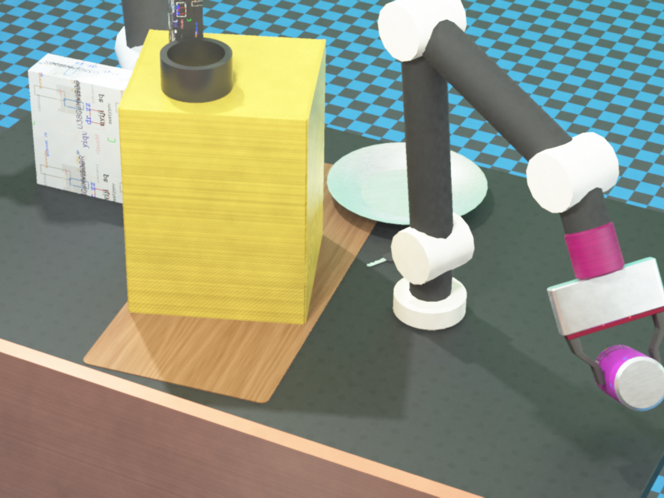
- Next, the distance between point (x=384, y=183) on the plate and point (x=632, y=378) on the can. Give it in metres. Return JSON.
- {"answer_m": 0.72}
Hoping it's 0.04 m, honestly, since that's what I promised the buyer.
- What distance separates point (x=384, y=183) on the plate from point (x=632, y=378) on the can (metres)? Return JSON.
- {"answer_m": 0.72}
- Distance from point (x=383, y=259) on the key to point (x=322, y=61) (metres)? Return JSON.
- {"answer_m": 0.32}
